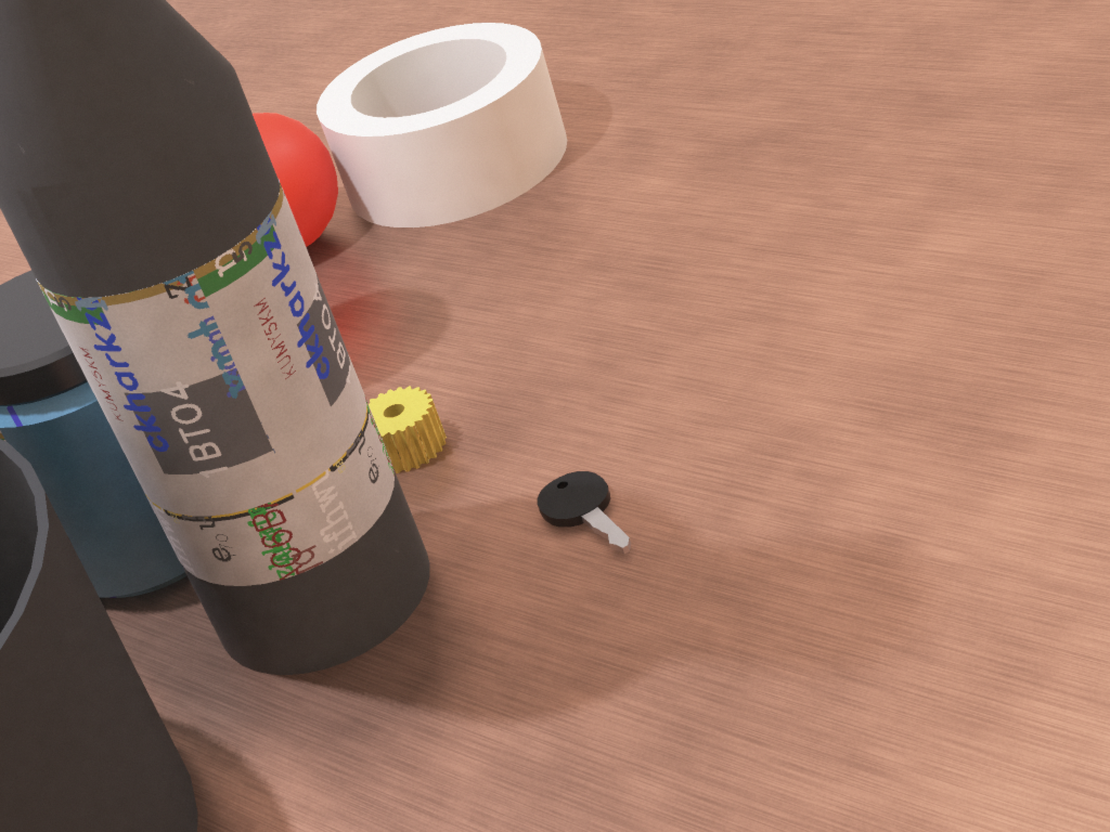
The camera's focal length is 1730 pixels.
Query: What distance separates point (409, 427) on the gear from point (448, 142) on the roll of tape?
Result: 18.3 cm
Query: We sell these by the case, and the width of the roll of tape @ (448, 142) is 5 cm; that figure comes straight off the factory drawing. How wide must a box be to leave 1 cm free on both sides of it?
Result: 7 cm
